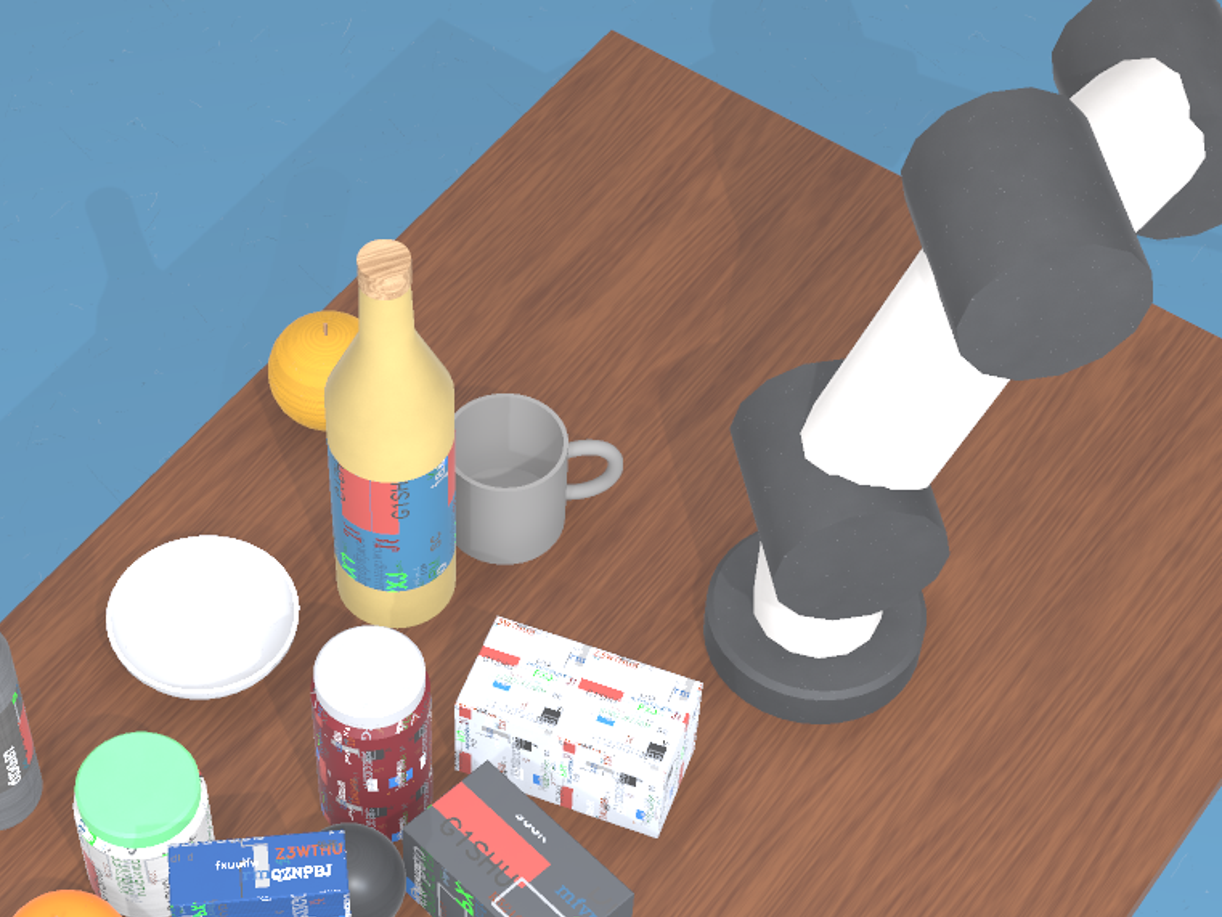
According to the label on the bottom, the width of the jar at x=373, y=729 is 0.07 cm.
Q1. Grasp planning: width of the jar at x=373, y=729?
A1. Roughly 0.07 m. The 0.07 cm figure must have the wrong number or unit.

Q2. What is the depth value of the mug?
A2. 1.76 m.

